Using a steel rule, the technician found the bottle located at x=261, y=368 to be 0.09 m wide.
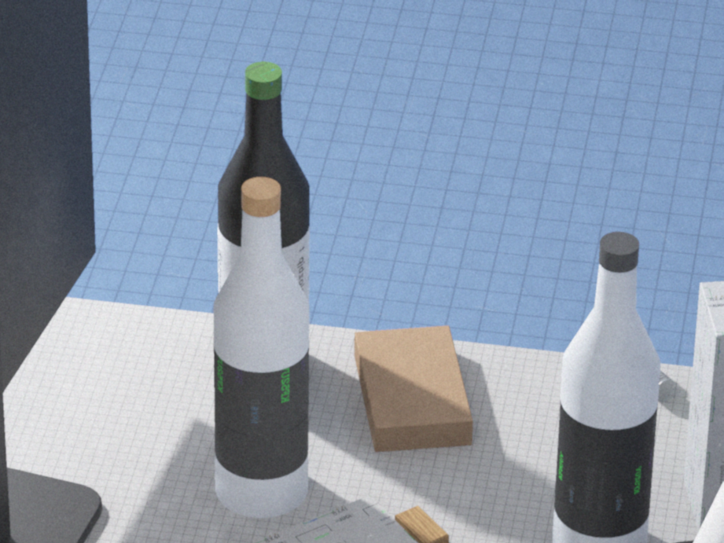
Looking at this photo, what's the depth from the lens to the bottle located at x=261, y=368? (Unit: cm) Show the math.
Physical size ~ 9.0 cm (as stated)
Edges: (214, 347), (308, 347)
Apparent size = 308 - 214 = 94 px
Focal length ~ 3960 px
Depth = focal length * physical size / apparent size = 3960 * 9.0 / 94 = 379.1 cm
